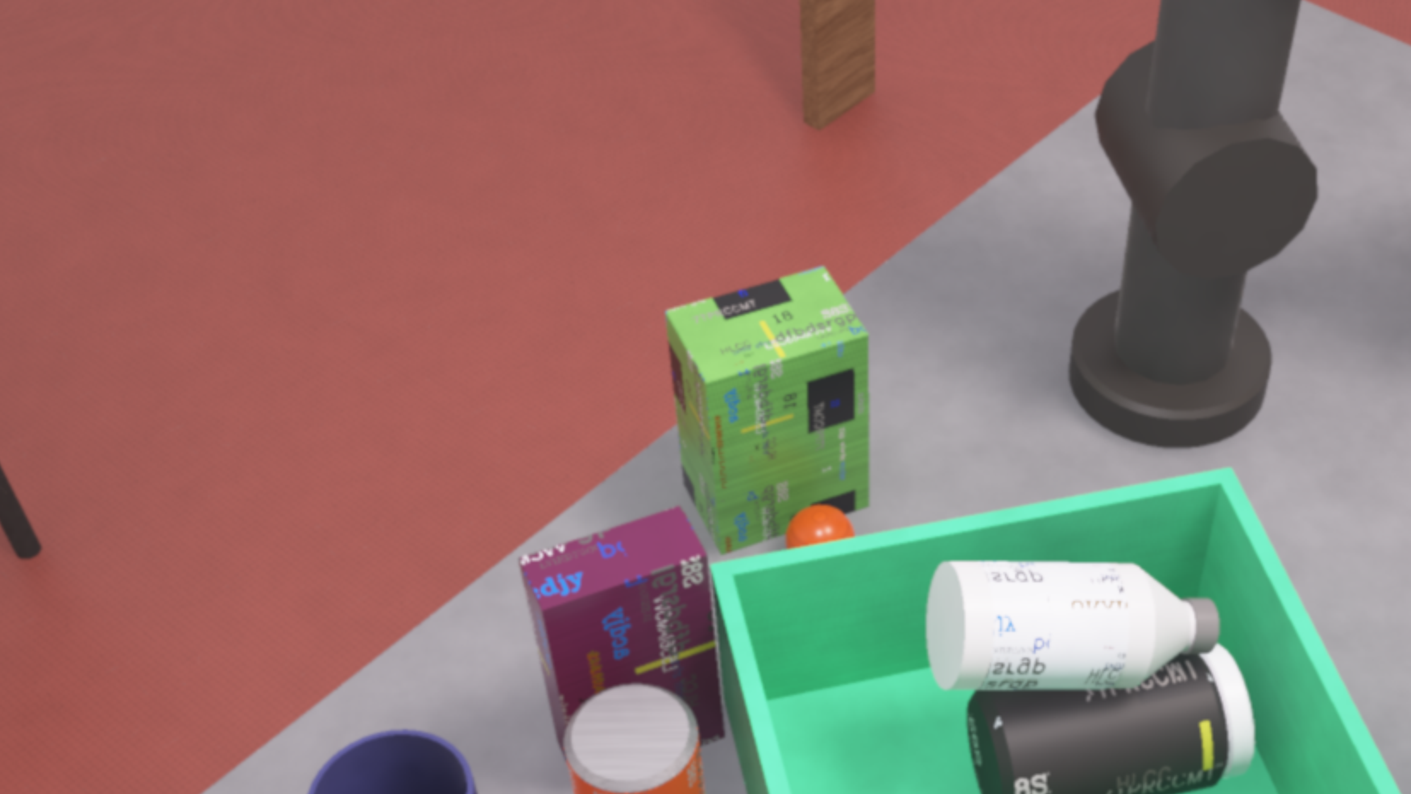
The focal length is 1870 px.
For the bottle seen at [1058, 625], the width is 2.5 inches.
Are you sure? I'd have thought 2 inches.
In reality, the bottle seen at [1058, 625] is 2.5 inches wide.
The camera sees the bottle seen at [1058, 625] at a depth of 37.3 inches.
